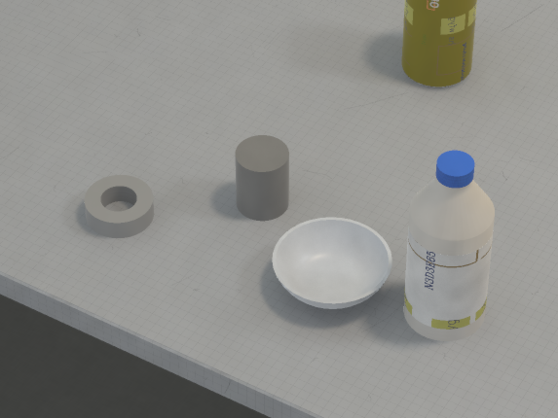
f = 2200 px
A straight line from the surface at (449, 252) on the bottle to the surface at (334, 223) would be 0.16 m long.
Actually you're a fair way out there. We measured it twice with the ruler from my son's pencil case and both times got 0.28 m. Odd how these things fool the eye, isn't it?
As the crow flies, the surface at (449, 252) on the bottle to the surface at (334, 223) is 0.28 m.
